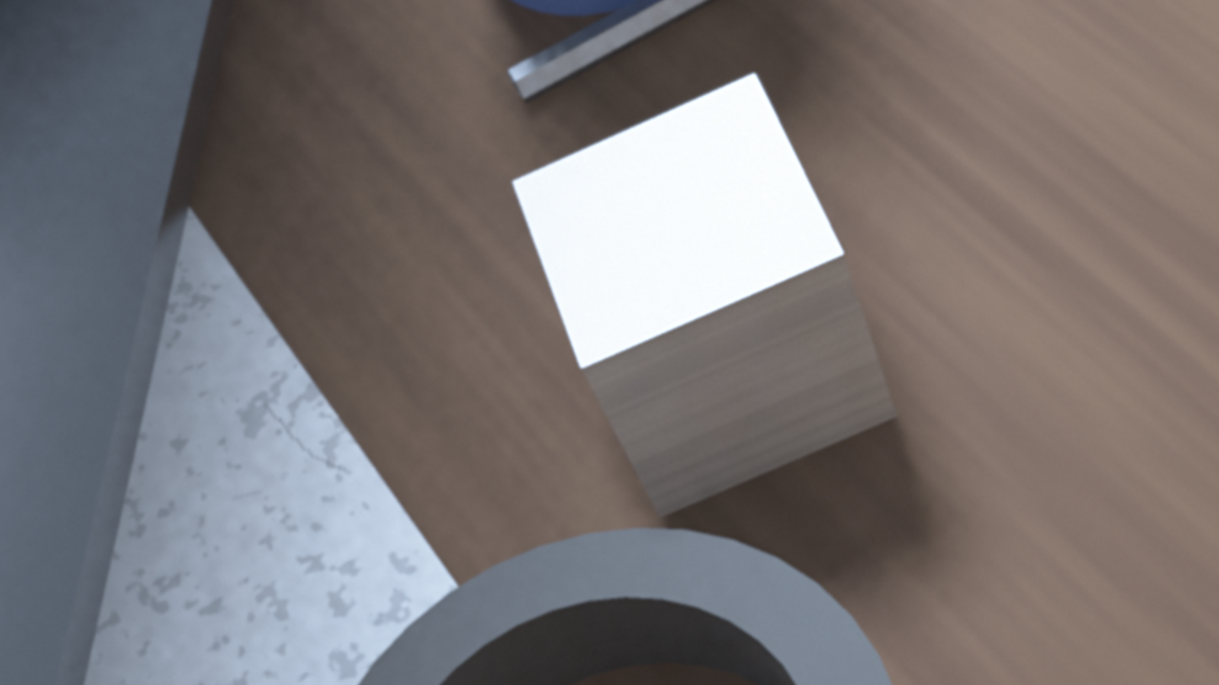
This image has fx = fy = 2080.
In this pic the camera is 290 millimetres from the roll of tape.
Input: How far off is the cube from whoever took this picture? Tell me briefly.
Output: Depth: 279 millimetres.
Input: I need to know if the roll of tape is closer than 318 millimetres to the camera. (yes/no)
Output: yes
